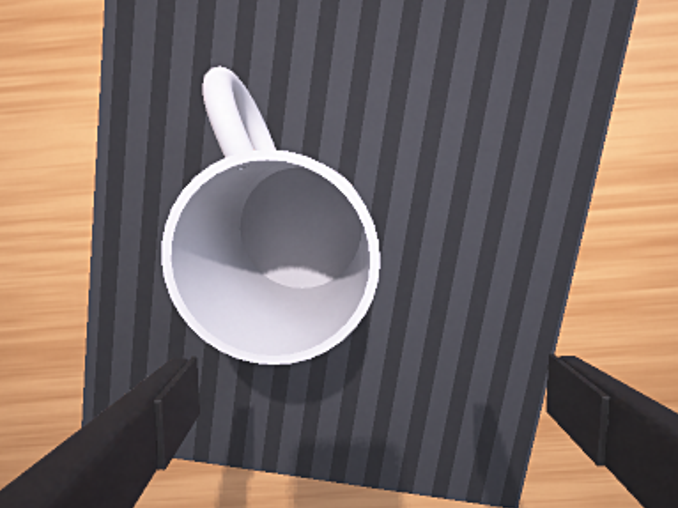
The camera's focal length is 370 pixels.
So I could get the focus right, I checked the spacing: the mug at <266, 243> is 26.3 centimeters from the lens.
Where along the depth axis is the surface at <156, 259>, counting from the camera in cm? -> 27.3 centimetres.
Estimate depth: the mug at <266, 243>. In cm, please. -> 26.3 centimetres.
